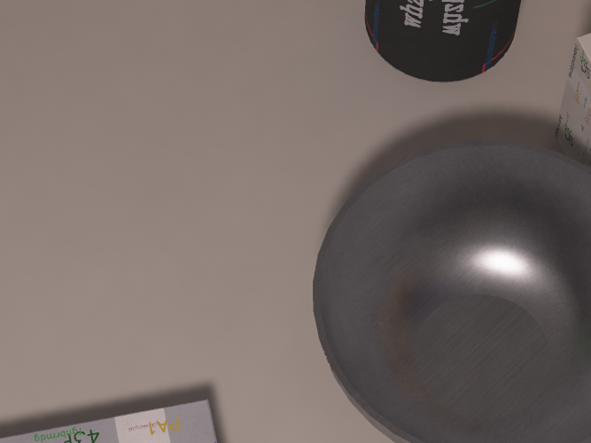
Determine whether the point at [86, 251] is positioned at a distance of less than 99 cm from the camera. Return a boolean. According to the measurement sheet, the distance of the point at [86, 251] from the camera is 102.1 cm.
false
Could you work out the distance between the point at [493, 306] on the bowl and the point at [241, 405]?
12.9 cm
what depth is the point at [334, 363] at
That's 92.1 cm.
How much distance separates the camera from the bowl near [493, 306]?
Depth: 100.4 cm.
